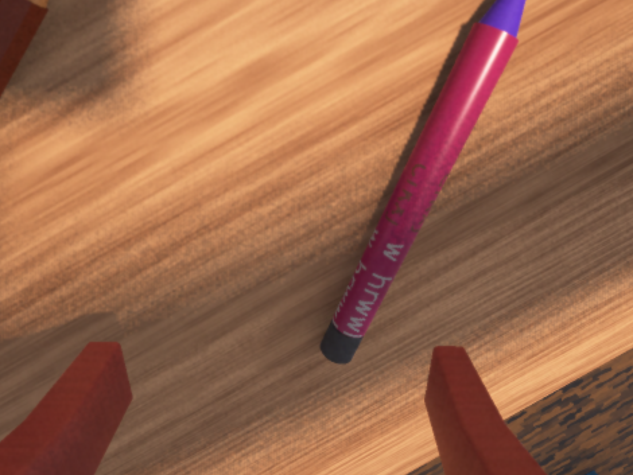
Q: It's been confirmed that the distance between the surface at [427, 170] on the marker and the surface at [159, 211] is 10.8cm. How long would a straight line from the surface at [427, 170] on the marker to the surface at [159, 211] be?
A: 10.8cm.
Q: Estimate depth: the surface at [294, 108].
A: 16.8cm.
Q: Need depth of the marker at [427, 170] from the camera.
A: 17.7cm.
